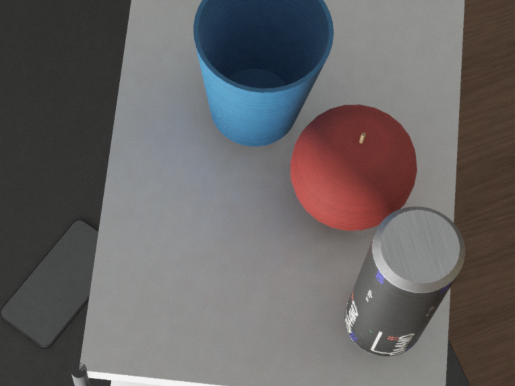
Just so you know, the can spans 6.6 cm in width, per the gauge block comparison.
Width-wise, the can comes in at 6.6 cm.
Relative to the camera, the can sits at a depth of 89.4 cm.
